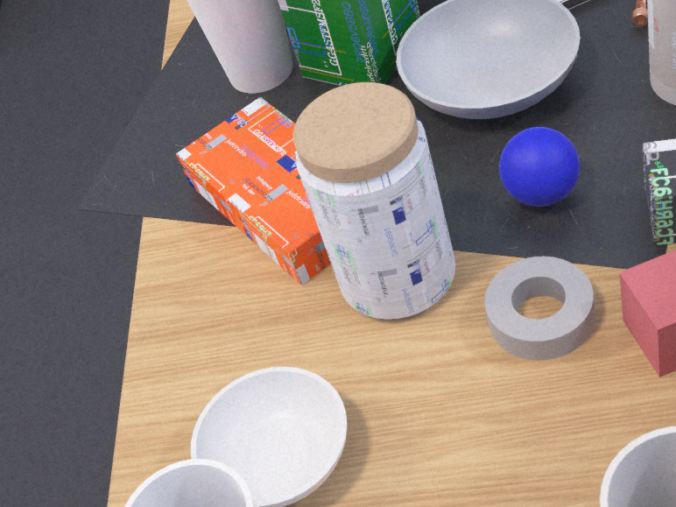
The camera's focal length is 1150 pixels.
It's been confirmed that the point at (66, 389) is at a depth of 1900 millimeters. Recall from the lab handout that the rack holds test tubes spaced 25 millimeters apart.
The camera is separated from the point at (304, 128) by 637 millimeters.
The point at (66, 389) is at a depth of 1900 millimeters.
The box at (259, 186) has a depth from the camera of 766 millimeters.
